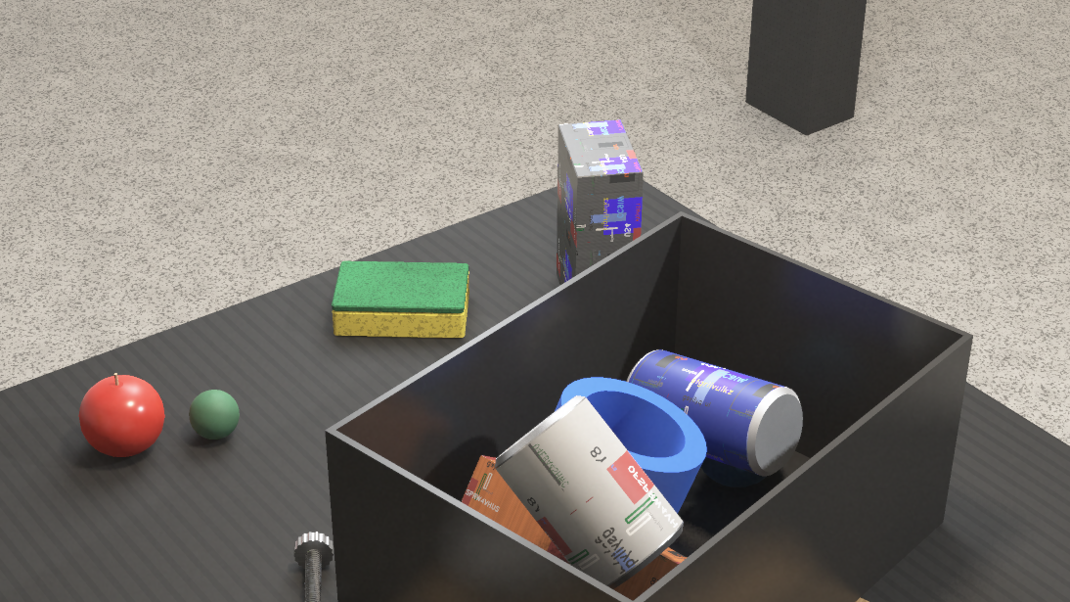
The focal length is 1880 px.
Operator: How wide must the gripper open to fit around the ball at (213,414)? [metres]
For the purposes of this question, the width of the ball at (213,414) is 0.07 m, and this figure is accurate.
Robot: 0.07 m.
